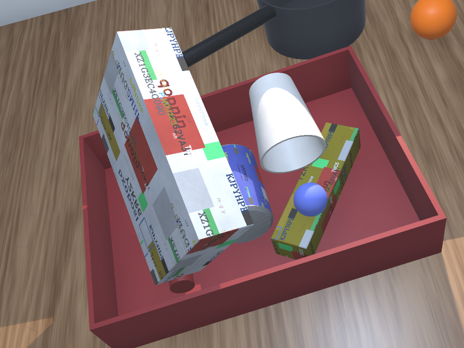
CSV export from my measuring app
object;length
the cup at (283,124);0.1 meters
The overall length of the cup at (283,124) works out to 0.1 meters.
